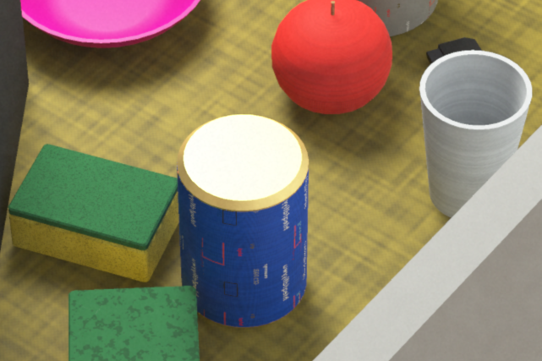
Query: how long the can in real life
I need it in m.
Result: 0.13 meters.
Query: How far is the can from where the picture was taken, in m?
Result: 1.37 meters.
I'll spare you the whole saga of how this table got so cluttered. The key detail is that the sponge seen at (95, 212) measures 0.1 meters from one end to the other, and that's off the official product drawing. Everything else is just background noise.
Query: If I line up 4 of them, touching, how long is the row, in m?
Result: 0.4 meters.
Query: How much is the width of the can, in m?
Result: 0.08 meters.
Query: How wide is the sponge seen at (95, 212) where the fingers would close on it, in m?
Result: 0.07 meters.
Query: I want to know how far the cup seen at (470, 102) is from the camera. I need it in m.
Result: 1.55 meters.
